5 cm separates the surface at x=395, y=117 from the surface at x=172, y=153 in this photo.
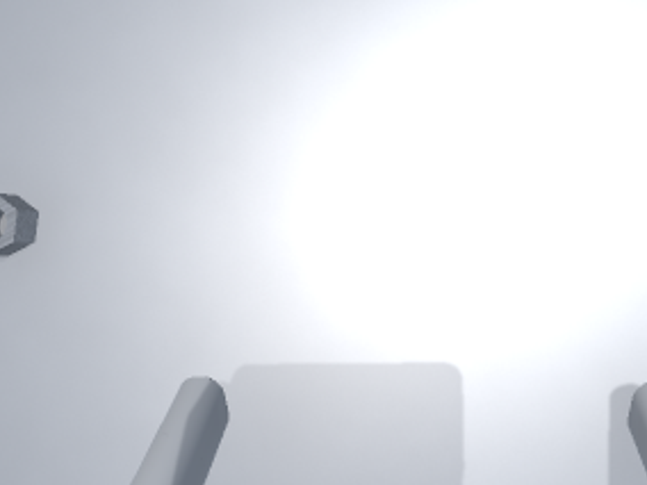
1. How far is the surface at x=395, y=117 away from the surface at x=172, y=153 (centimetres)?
5
